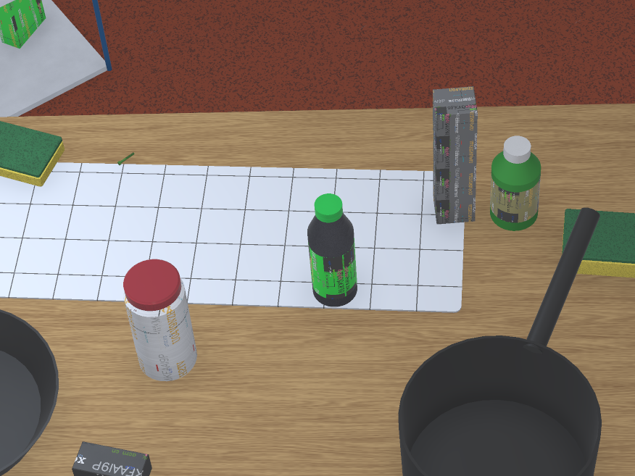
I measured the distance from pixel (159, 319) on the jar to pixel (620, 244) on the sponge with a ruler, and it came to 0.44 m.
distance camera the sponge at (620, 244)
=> ~1.64 m
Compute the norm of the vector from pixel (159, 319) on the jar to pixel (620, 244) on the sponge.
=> 0.44 m
